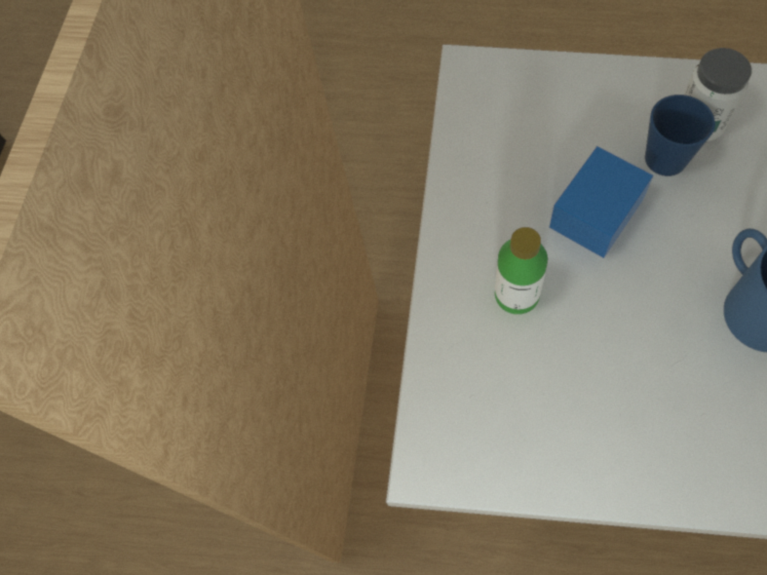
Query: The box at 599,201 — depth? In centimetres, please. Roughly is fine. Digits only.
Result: 80
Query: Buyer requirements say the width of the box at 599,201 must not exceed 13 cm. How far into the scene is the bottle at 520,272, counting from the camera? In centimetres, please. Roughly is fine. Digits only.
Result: 72
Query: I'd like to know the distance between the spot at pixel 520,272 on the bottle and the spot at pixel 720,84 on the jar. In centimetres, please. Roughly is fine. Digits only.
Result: 33
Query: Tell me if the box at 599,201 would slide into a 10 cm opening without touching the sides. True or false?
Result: true
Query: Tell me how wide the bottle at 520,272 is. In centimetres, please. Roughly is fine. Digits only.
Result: 5
